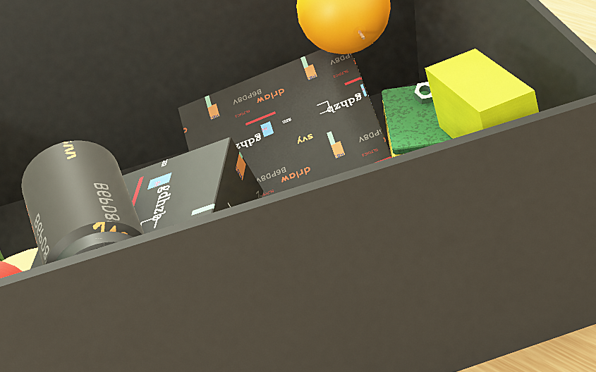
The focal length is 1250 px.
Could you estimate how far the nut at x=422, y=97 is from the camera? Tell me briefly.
105.9 centimeters or so.
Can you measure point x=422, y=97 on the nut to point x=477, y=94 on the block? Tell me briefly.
Roughly 12.3 centimeters in a straight line.
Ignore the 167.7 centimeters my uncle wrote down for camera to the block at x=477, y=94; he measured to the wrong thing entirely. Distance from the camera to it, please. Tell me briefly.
Depth: 93.9 centimeters.
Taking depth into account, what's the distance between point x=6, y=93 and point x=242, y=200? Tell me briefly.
About 32.6 centimeters apart.
